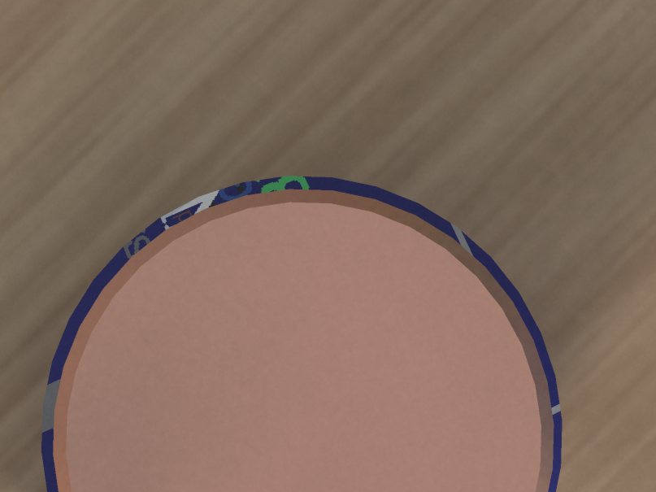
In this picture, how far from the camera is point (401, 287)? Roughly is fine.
It's roughly 40 cm from the lens.
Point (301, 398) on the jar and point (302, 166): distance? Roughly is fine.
Estimated: 12 cm.
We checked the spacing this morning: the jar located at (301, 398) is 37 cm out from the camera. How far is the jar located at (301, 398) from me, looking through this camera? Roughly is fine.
The depth is 37 cm.
